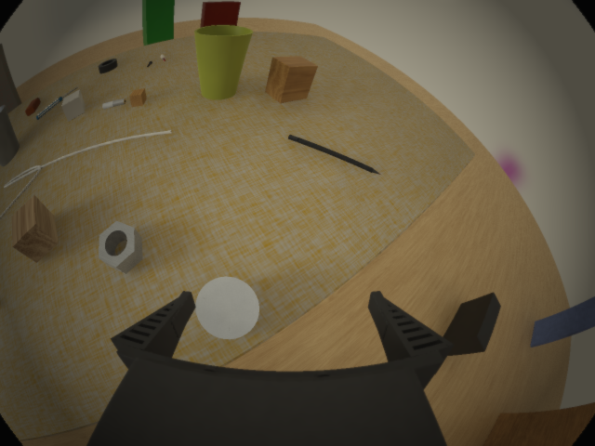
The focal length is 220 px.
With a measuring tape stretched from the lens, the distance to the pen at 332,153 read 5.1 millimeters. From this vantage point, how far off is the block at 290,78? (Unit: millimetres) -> 290 millimeters
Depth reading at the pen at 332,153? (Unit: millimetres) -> That 5.1 millimeters doesn't fit this picture. I'd estimate 284 millimeters.
